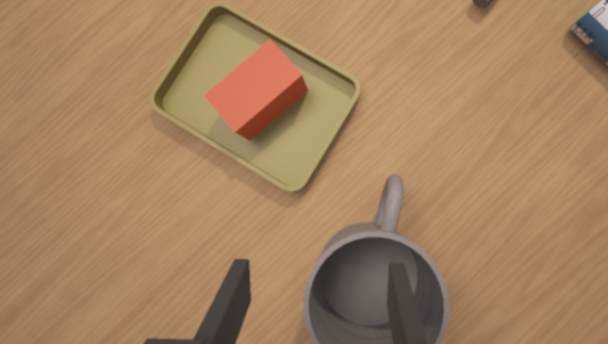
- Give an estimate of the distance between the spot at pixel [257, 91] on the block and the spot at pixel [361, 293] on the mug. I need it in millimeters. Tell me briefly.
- The distance is about 172 mm.
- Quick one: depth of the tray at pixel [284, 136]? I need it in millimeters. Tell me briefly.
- Around 312 mm.
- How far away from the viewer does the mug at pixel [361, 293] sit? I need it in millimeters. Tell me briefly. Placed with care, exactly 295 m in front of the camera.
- It looks closer to 295 mm, so I'd double-check that 295 m.
